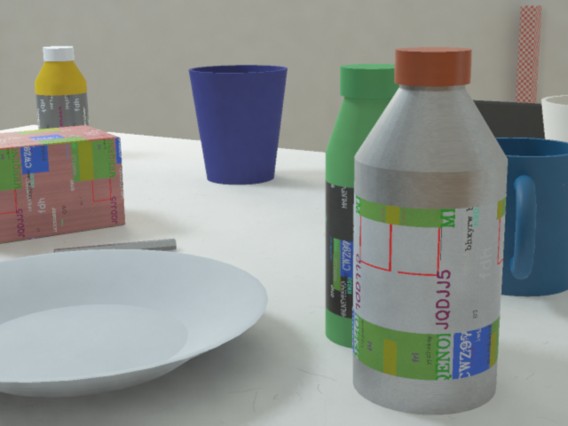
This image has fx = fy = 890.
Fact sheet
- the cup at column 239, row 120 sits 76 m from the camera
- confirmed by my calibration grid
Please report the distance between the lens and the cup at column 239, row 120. 76 m can't be right. It looks like about 76.3 cm.
